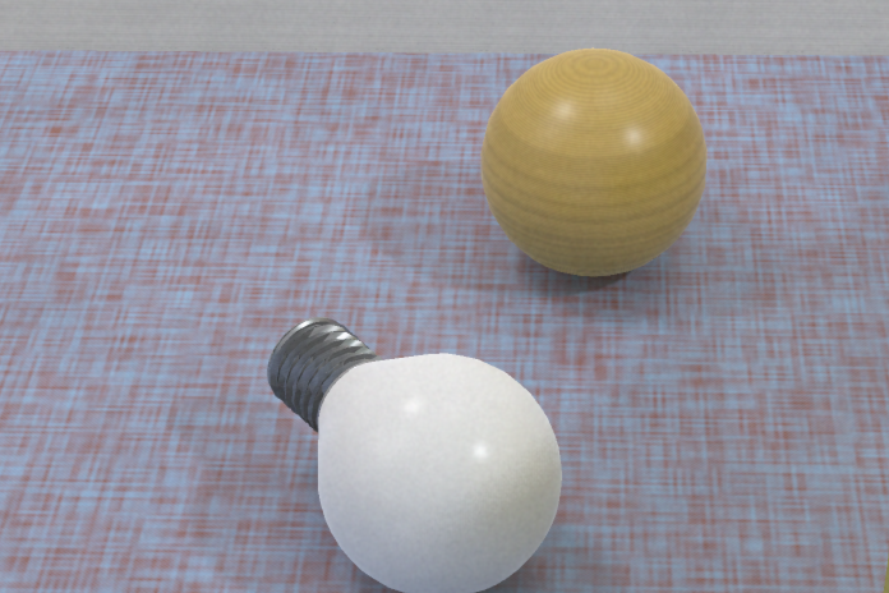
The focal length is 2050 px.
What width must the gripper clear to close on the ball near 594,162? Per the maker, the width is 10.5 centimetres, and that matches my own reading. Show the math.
Actual span ~ 10.5 cm, as given
So the width is 10.5 cm.
